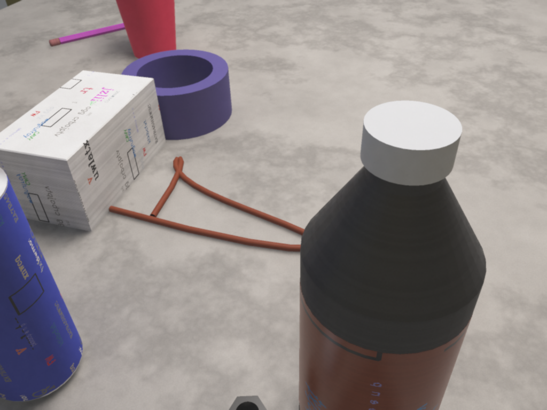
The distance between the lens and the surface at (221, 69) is 50 centimetres.
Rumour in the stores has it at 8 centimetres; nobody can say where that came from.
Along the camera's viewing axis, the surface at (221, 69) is 50 centimetres out.
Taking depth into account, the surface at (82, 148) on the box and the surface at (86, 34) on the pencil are 41 centimetres apart.
